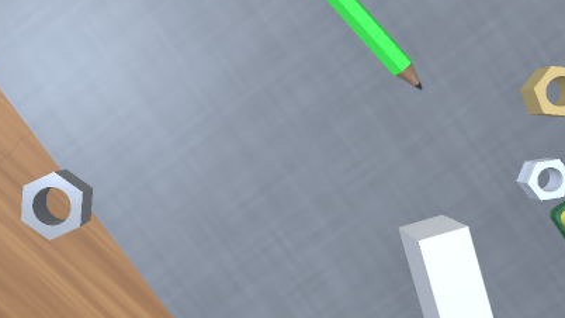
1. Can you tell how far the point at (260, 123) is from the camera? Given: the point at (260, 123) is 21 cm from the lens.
21 cm.
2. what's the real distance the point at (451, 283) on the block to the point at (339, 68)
~10 cm.
